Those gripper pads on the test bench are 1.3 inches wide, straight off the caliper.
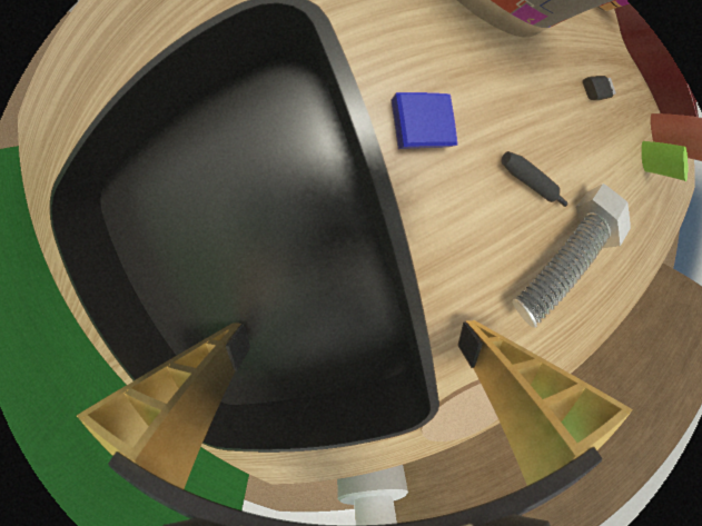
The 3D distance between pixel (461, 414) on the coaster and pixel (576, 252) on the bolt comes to 5.4 inches.
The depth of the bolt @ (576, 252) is 3.1 inches.
